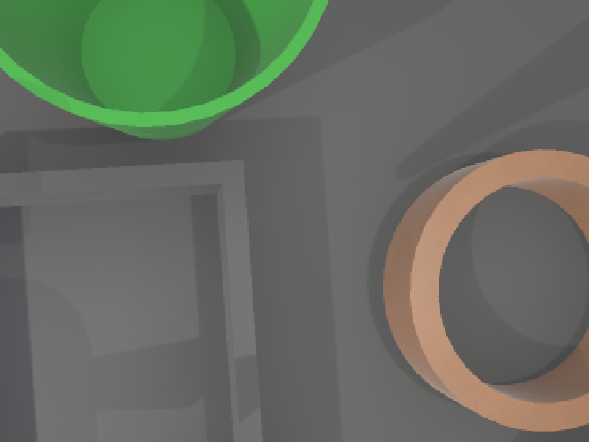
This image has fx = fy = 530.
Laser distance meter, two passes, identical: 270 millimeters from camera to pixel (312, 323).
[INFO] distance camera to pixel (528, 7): 303 millimeters
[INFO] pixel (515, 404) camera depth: 254 millimeters
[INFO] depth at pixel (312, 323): 270 millimeters
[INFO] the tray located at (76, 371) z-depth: 241 millimeters
